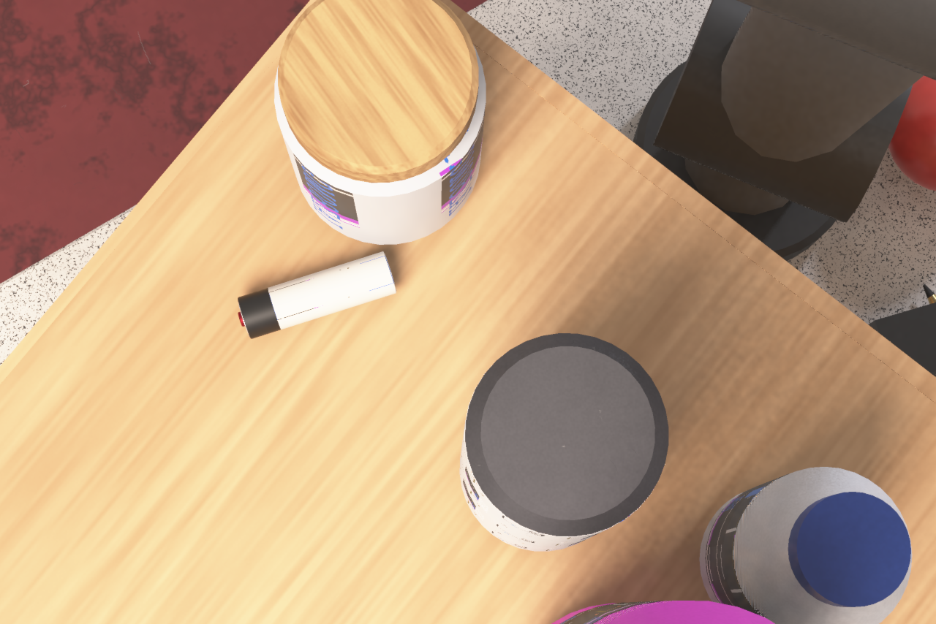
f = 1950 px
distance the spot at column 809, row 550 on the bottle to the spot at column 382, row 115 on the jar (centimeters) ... 17
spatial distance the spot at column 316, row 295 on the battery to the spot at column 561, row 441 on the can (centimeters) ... 15
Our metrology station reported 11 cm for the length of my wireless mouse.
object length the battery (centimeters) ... 5
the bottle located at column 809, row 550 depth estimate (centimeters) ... 51
